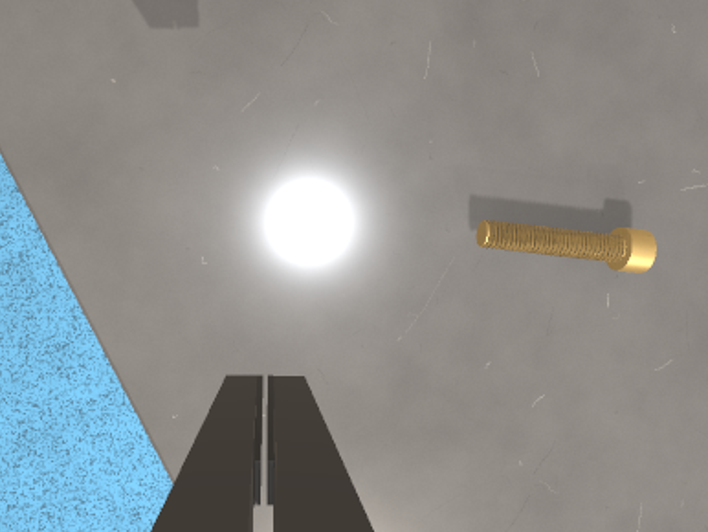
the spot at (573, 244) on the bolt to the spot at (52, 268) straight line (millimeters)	849
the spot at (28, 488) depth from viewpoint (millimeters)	930
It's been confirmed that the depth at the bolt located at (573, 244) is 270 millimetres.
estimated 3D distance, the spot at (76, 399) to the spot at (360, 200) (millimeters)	835
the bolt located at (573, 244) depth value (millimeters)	270
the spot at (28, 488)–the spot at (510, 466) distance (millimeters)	906
